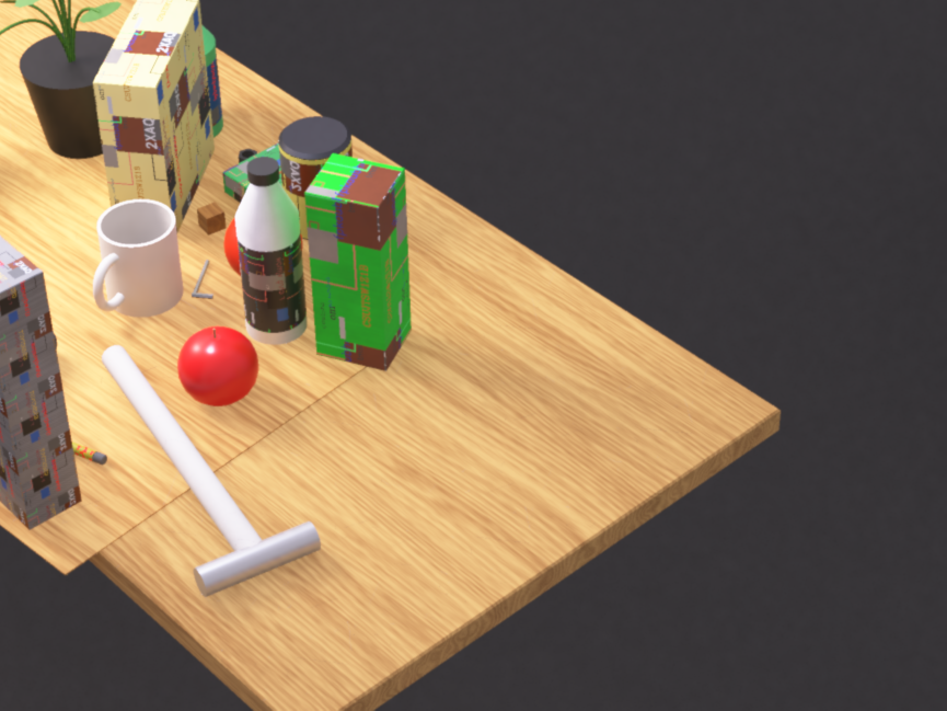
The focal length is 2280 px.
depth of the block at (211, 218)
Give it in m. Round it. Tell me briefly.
2.3 m from the camera.

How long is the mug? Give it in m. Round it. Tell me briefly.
It comes to about 0.1 m.

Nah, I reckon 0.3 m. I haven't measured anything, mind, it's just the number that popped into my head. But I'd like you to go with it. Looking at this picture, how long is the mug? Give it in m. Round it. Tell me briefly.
Looks like 0.1 m.

